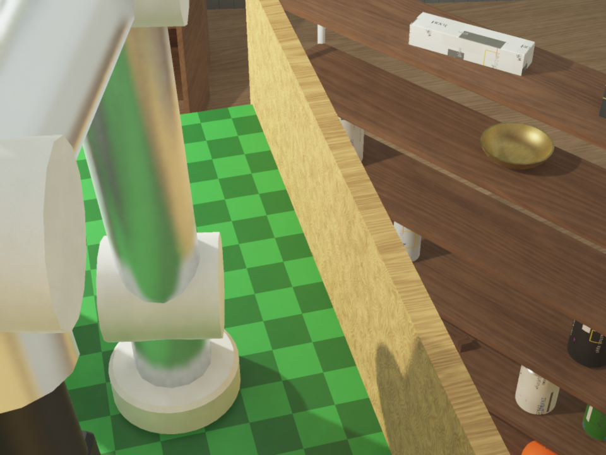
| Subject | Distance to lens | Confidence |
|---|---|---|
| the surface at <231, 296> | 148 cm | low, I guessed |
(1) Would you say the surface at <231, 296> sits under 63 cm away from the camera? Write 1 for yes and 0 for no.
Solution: 0
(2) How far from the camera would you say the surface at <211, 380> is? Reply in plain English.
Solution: Looks like 80 cm.
